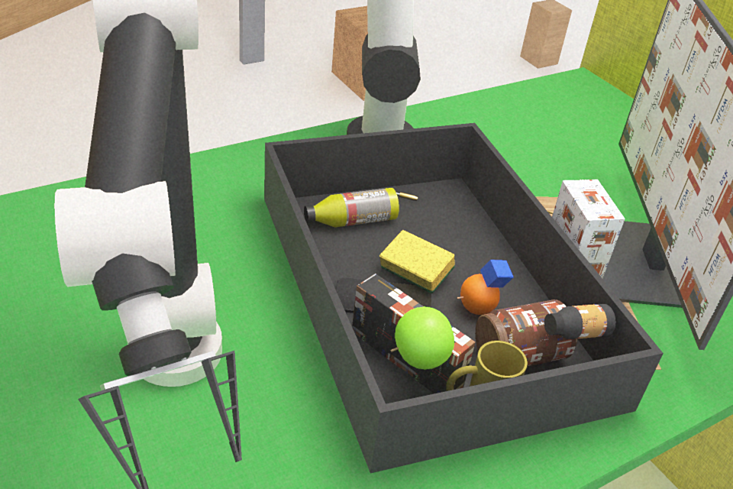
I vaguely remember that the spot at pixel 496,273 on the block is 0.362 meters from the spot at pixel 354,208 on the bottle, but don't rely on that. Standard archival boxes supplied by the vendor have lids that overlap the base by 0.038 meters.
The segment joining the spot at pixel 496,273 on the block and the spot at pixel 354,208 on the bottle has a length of 0.294 meters.
